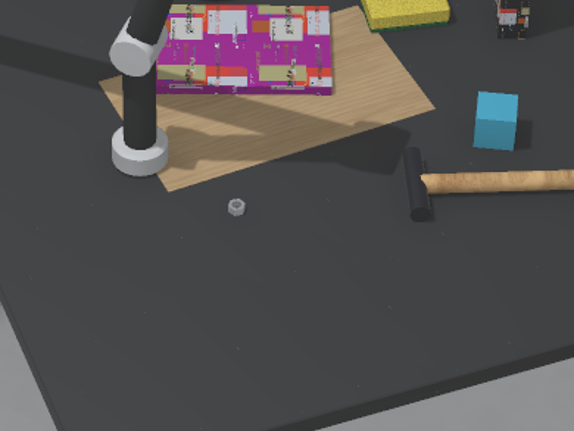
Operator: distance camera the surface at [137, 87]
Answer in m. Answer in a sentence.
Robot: The distance between the lens and the surface at [137, 87] is 3.43m.
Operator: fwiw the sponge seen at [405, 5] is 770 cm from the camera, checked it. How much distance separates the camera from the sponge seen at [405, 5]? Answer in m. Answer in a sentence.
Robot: The camera is separated from the sponge seen at [405, 5] by 7.7m.
